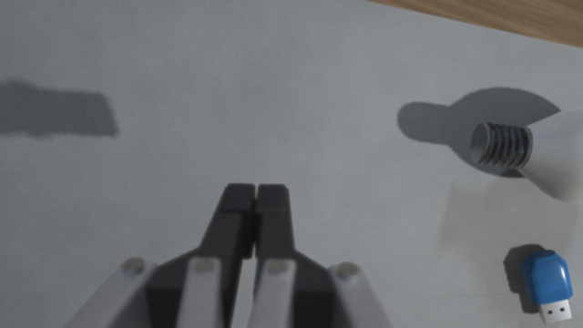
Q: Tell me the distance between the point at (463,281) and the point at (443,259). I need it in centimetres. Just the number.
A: 1.6
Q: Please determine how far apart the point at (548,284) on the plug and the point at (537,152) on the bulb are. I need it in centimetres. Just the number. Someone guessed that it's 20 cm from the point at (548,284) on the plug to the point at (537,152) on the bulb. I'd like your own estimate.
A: 7
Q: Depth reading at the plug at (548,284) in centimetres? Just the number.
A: 18.5
